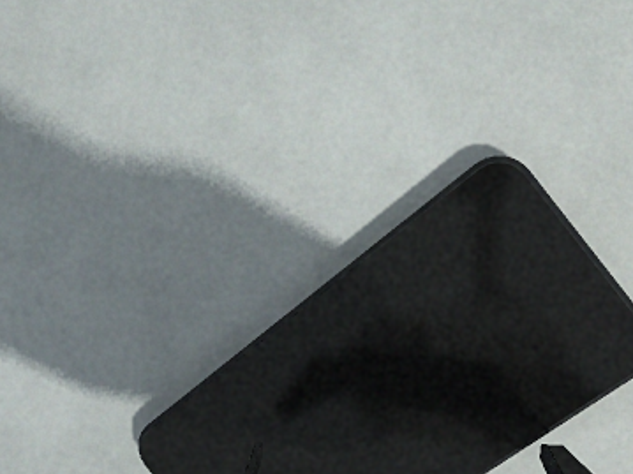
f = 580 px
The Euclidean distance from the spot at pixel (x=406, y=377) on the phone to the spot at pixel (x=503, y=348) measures 30 millimetres.
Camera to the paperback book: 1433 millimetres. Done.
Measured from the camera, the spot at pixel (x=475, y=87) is 164 millimetres away.
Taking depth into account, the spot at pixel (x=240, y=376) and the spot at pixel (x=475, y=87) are 113 millimetres apart.
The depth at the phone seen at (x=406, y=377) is 170 millimetres.
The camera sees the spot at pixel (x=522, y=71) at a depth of 160 millimetres.
